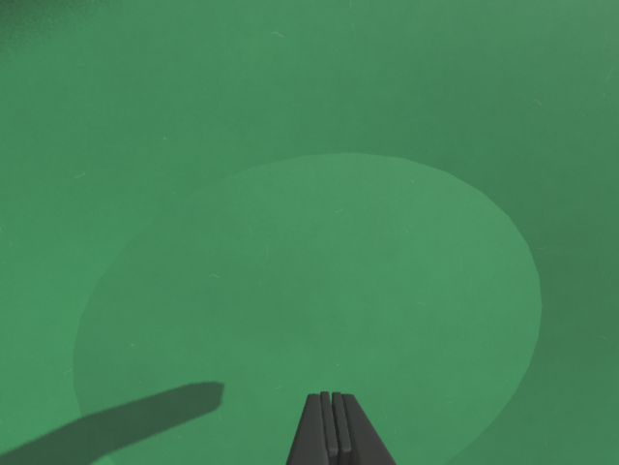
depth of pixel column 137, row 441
6.3 in

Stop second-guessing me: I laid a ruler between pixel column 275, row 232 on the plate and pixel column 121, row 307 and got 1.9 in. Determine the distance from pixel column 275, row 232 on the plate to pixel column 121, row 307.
1.9 in

